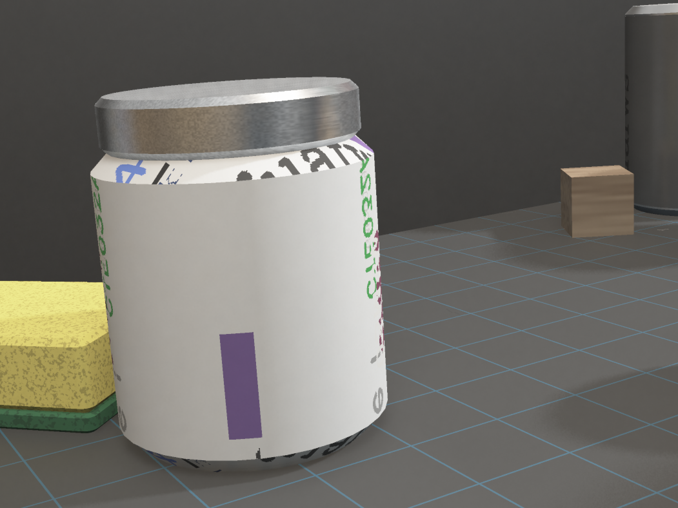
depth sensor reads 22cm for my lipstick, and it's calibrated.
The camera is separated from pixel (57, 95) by 76.5cm.
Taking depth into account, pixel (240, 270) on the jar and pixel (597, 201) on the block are 30.2cm apart.
